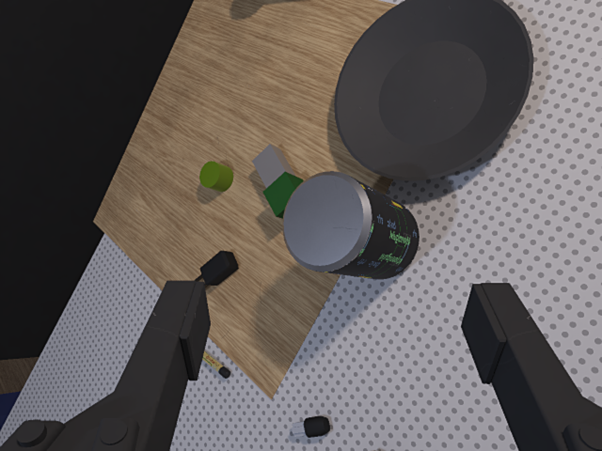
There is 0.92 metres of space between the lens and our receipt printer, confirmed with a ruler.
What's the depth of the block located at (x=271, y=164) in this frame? ~0.474 metres.
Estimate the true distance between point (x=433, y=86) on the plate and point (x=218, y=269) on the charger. ~0.283 metres.
